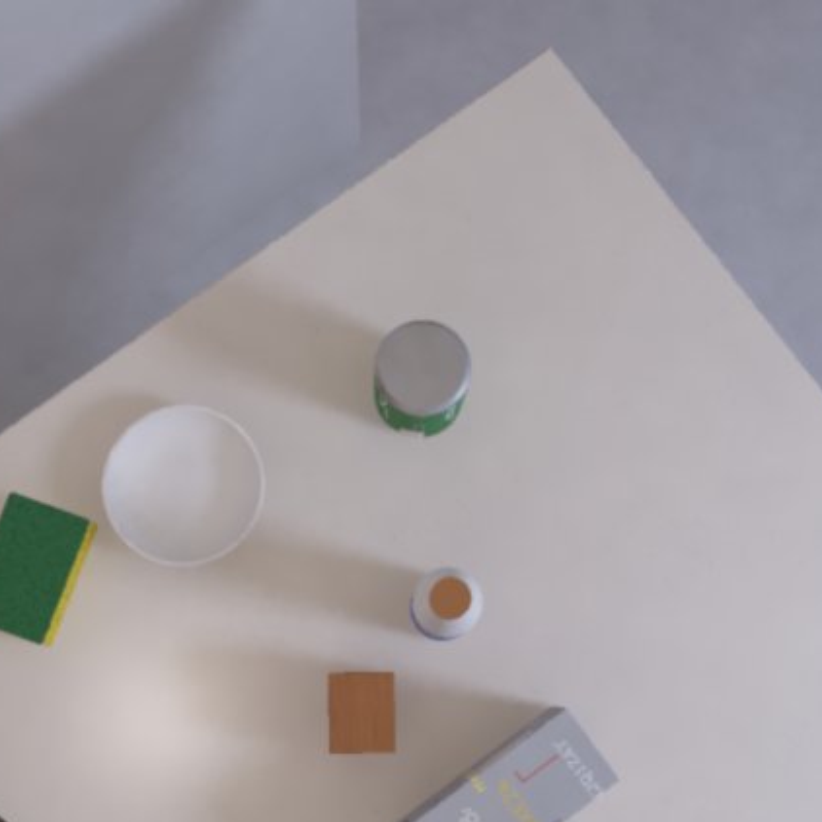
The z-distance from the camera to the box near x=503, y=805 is 1.084 m.
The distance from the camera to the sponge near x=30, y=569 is 1.165 m.
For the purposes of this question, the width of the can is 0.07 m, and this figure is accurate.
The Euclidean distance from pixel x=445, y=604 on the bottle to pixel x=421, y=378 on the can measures 0.178 m.
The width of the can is 0.07 m.
